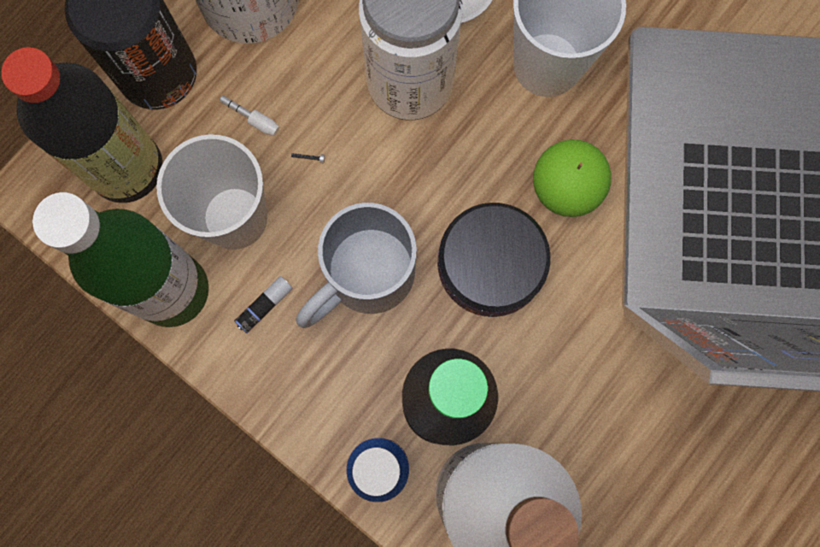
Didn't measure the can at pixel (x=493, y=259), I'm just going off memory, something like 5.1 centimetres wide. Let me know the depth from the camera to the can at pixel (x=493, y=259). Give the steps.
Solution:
True size ≈ 8.5 cm
Opposite edges: (437, 259), (550, 259)
Size in the image = 550 − 437 = 113 px
Focal length ≈ 910 px
Depth = focal length × true size ÷ size in the image = 910 × 8.5 ÷ 113 = 68.5 cm
